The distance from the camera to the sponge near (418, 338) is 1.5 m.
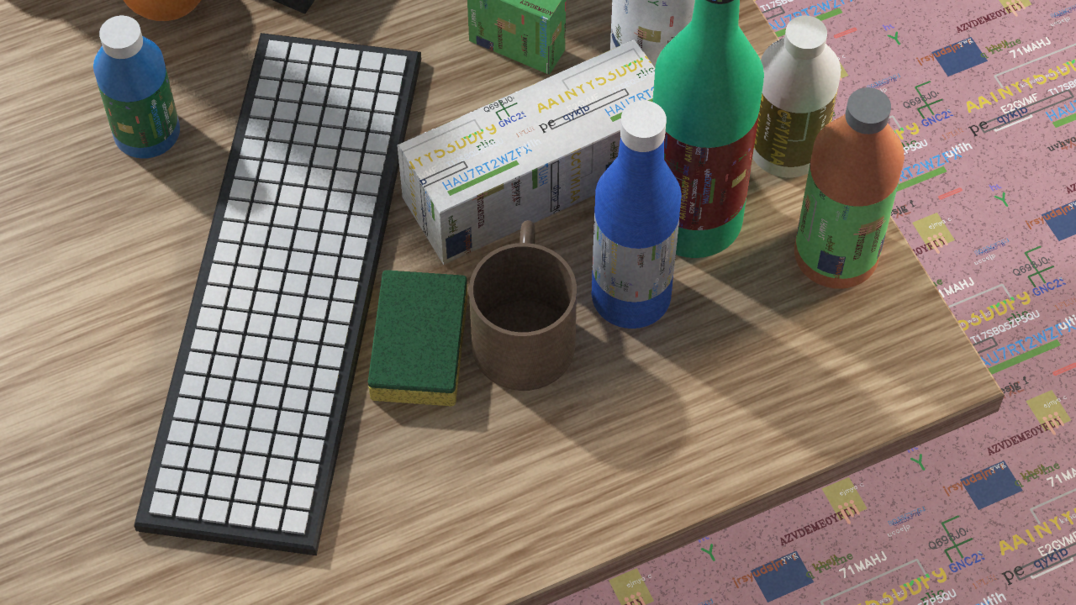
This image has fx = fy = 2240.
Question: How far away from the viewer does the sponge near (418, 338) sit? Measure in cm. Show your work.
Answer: Distance from the camera = 150.0 cm (as stated)
Answer: 150.0 cm
